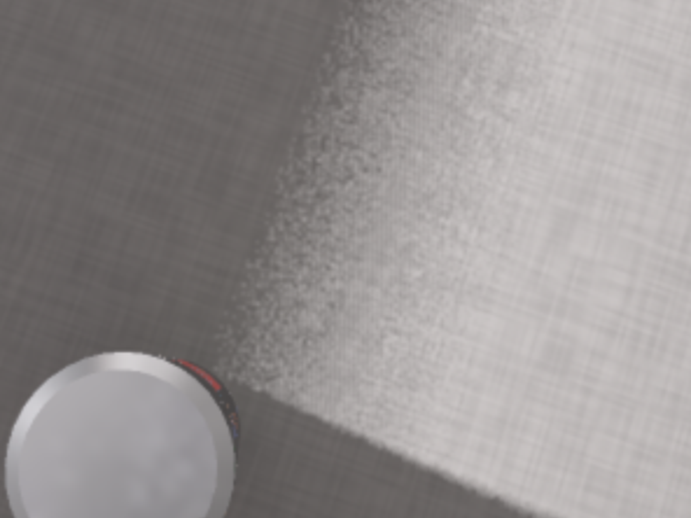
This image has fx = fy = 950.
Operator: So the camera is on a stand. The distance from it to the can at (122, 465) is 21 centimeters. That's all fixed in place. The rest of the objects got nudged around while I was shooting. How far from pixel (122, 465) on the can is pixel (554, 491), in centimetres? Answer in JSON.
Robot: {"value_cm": 19.2}
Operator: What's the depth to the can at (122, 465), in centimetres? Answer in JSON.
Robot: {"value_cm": 21}
